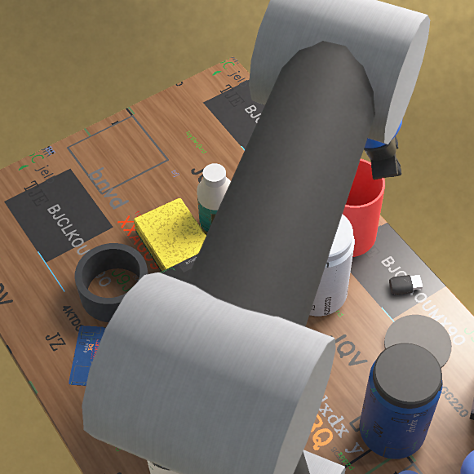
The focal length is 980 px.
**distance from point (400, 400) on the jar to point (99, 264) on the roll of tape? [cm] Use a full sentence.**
Measured in 3D, the distance from point (400, 400) on the jar to point (99, 264) on the roll of tape is 47.1 cm.

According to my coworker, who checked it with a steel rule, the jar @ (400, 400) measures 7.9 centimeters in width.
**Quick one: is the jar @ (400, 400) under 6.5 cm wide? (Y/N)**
N.

